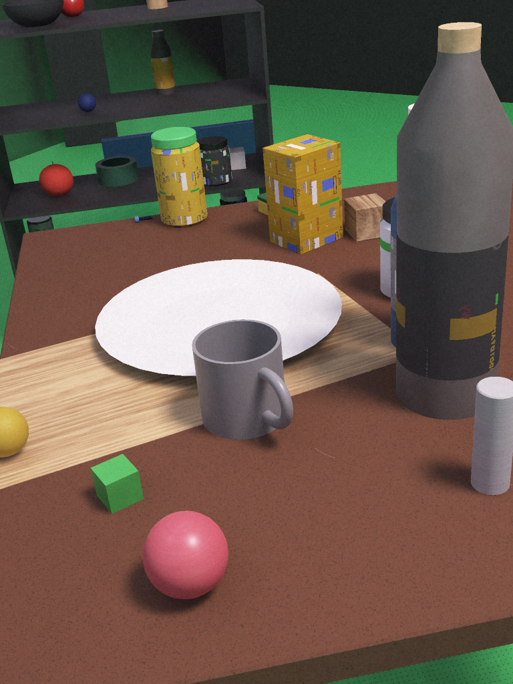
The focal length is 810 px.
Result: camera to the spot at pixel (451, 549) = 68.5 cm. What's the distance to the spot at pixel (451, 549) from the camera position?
68.5 cm

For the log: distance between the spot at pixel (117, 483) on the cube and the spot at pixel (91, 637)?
15.2 cm

